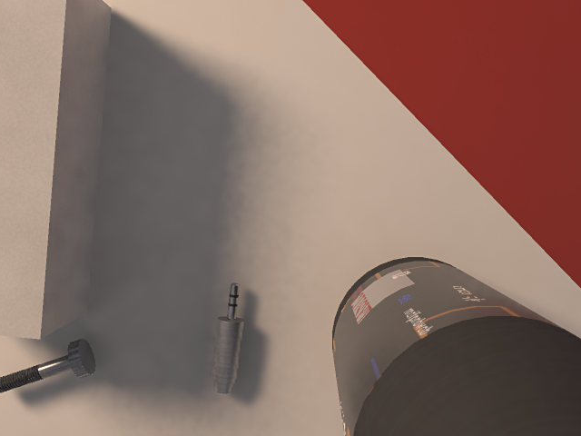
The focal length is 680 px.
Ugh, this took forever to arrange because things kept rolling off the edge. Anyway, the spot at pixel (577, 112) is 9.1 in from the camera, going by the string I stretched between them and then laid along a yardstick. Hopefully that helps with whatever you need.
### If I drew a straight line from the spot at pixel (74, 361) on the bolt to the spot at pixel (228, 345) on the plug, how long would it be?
2 in.

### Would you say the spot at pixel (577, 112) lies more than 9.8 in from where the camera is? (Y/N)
N.

